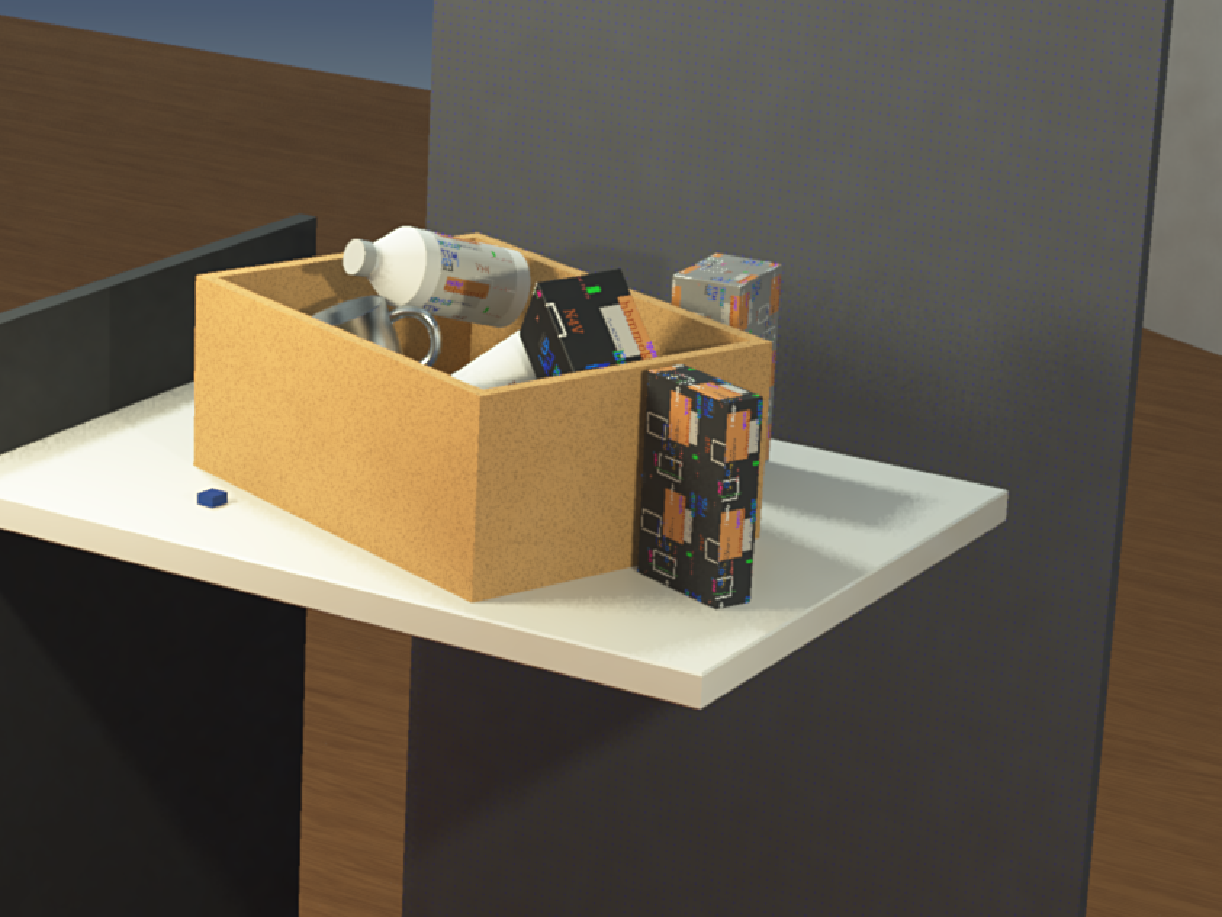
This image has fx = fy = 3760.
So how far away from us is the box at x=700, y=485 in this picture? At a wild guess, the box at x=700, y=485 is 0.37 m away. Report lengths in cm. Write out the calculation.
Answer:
Actual span ≈ 17.9 cm
Edge pixels: (693, 598), (706, 374)
Span in the image = √((706 - 693)² + (598 - 374)²) = 224 px
Distance = focal length · actual span / span in the image = 3760 · 17.9 / 224 = 300.5 cm
